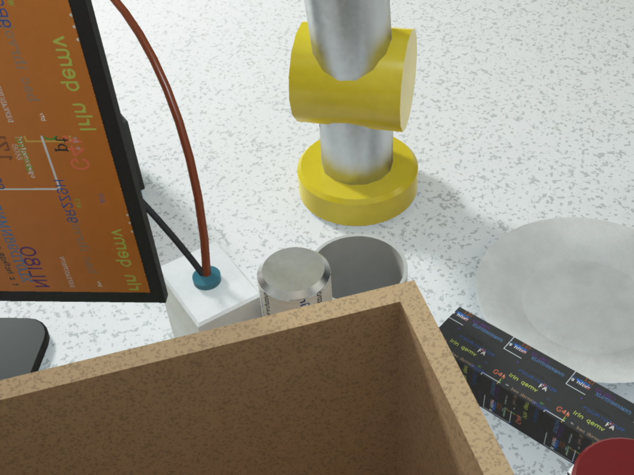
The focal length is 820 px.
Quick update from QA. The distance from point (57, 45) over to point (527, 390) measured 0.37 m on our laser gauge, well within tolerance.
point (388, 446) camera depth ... 0.488 m
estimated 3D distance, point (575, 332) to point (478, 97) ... 0.336 m
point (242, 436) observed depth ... 0.442 m
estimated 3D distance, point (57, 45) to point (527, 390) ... 0.37 m
